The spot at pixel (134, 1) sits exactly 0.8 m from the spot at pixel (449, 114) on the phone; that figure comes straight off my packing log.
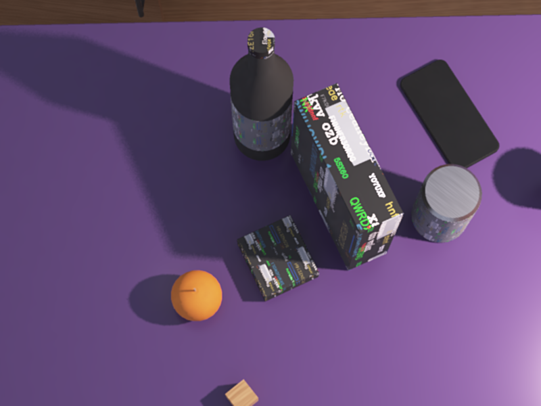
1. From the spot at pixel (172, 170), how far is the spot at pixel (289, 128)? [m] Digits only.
0.15
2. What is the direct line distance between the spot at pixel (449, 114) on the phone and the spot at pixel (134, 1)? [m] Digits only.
0.8
